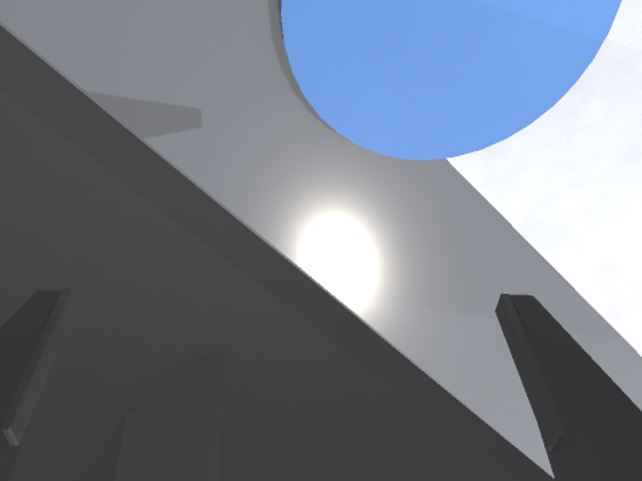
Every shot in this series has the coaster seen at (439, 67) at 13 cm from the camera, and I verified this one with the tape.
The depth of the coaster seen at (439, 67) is 13 cm.
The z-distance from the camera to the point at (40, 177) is 88.2 cm.
